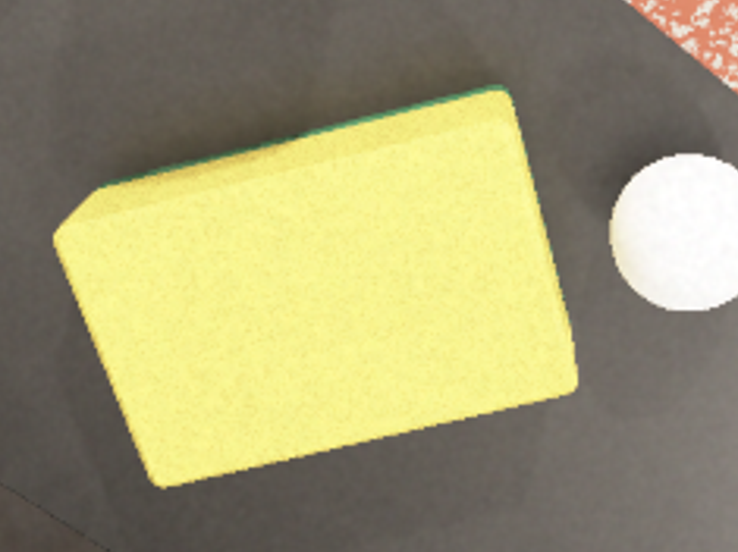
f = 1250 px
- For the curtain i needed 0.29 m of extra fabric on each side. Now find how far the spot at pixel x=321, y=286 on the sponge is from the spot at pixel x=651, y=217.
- That's roughly 0.081 m.
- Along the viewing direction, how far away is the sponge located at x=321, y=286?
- I'd estimate 0.305 m.
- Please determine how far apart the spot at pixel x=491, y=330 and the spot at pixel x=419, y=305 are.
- My estimate is 0.019 m.
